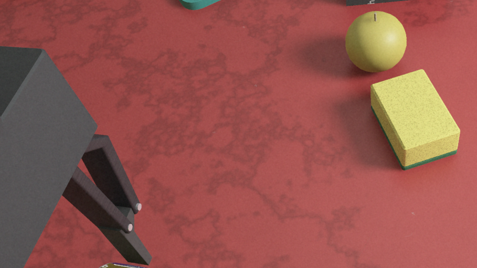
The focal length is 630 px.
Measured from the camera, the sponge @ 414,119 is 62 cm away.
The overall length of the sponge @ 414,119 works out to 10 cm.
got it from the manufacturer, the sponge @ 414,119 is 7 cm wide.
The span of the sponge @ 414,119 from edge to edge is 7 cm.
